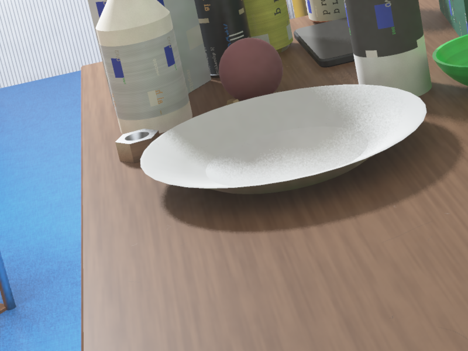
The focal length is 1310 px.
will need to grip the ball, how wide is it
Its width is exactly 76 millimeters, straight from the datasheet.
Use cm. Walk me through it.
Physical span ≈ 7.6 cm (from the question)
There's nothing to calculate: the width is 7.6 cm.
